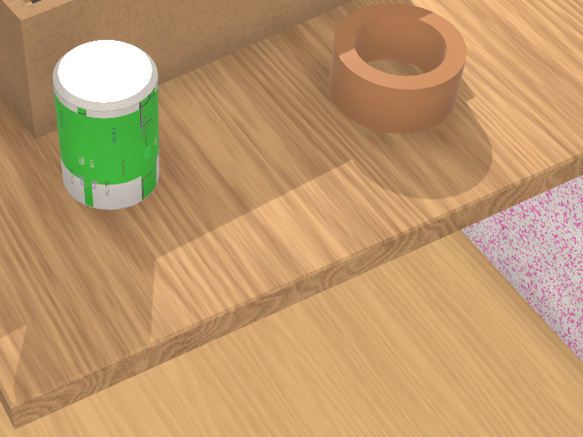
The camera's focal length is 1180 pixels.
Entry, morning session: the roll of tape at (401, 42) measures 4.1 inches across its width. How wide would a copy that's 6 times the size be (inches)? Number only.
24.6
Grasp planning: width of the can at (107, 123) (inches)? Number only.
2.9
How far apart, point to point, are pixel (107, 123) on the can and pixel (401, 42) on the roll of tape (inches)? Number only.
12.1
